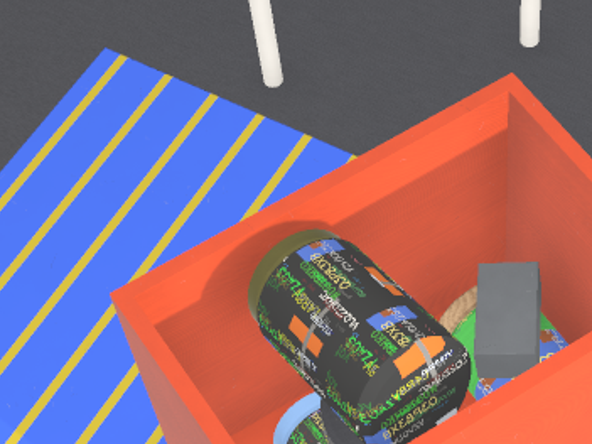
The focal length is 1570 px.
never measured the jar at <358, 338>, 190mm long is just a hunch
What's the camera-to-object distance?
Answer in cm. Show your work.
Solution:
True span ≈ 15.4 cm
Endpoints: (270, 250), (441, 421)
Span in the image = √((441 - 270)² + (421 - 250)²) = 242 px
Distance = focal length × true span / span in the image = 1570 × 15.4 / 242 = 99.9 cm
